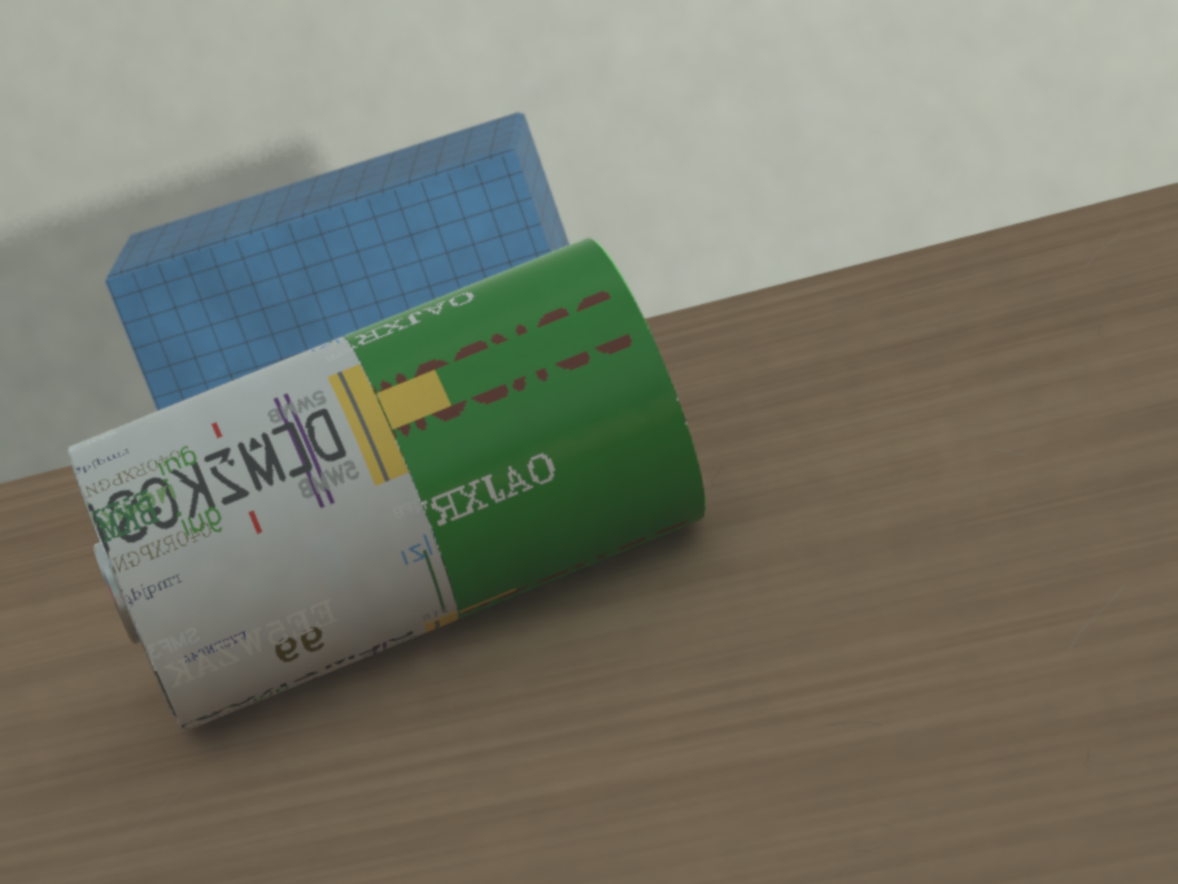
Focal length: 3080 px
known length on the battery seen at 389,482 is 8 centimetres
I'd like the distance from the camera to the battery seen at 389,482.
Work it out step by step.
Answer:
Physical span = 8.0 cm (given)
Edge pixels: (111, 595), (667, 370)
Span in the image = sqrt((667 - 111)^2 + (595 - 370)^2) = 600 px
Distance = focal length * physical span / span in the image = 3080 * 8.0 / 600 = 41.1 cm
